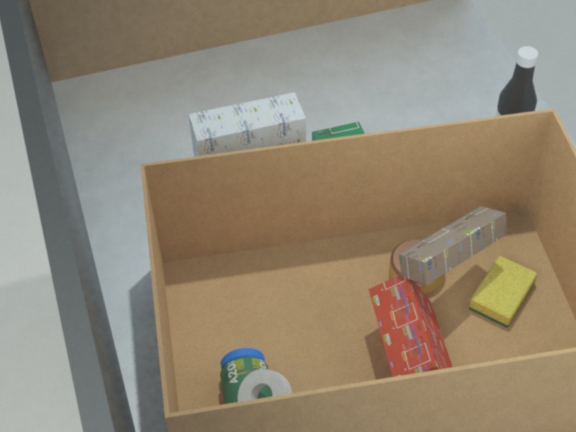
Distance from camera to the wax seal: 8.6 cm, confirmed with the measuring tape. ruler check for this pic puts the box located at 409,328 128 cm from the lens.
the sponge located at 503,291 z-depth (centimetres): 141
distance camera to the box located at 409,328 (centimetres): 128
